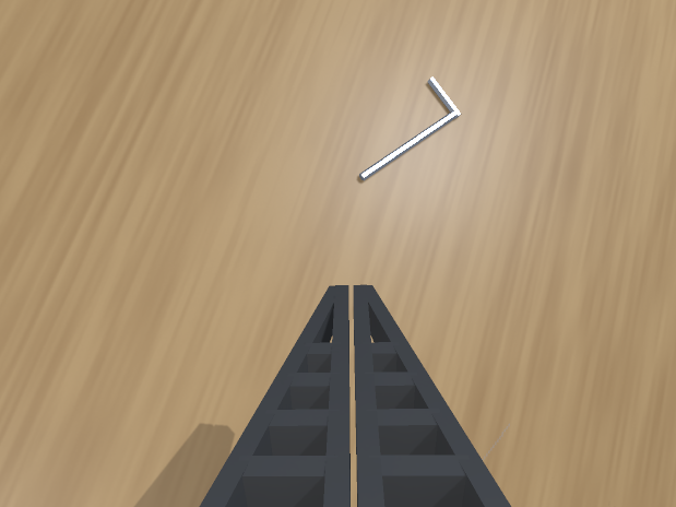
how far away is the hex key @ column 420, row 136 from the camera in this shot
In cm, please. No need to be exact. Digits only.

22

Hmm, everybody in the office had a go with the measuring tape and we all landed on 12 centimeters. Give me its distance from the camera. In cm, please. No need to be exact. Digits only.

12

